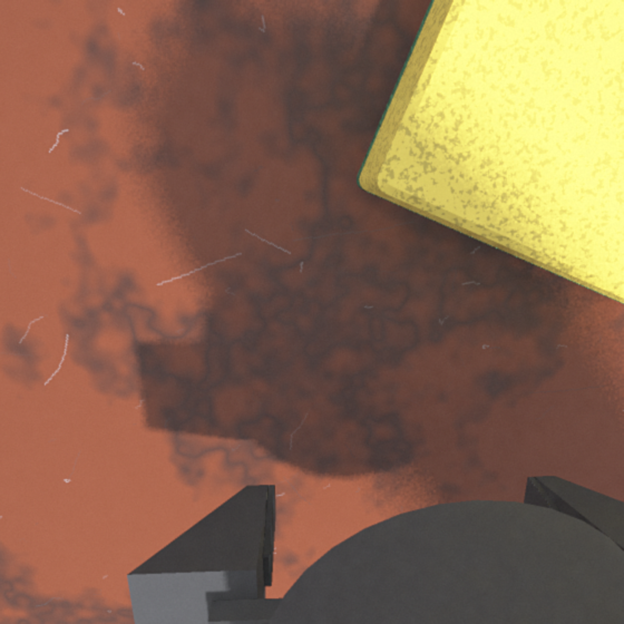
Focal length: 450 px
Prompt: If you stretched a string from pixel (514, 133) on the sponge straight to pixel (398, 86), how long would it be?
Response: 0.041 metres

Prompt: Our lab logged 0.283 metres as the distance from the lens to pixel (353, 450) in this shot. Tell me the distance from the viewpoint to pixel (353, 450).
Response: 0.283 metres

